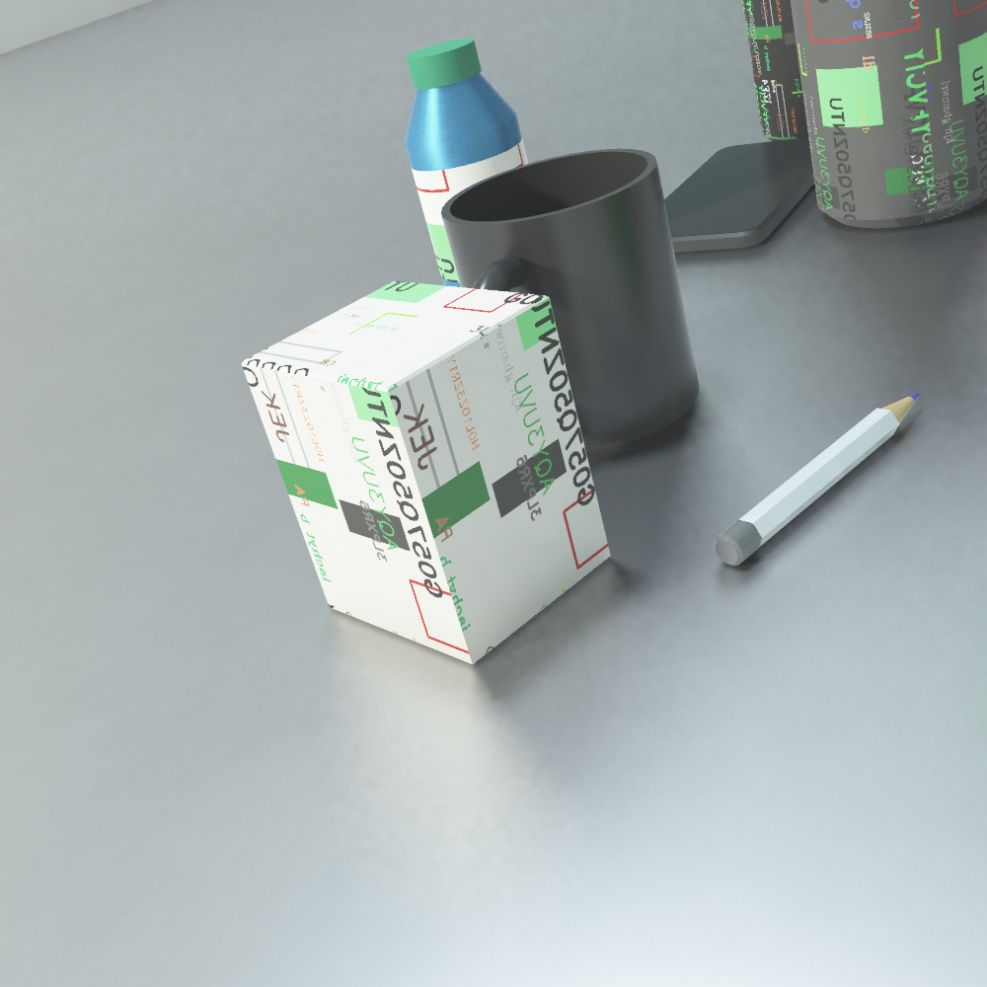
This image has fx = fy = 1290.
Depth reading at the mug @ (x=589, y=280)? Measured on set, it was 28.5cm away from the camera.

28.5cm

